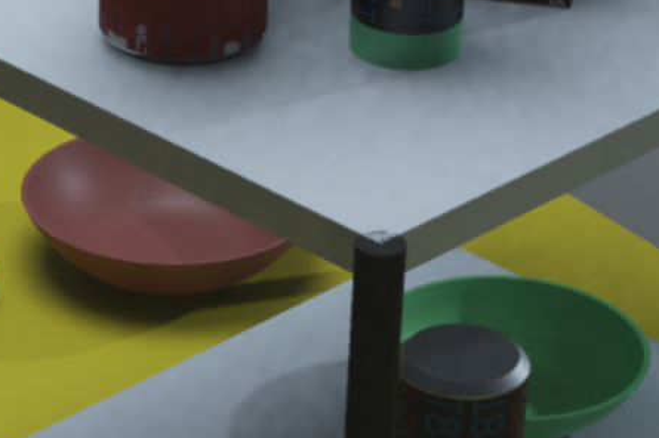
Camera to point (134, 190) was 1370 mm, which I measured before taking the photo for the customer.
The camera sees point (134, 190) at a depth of 1370 mm.
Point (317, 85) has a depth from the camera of 1004 mm.
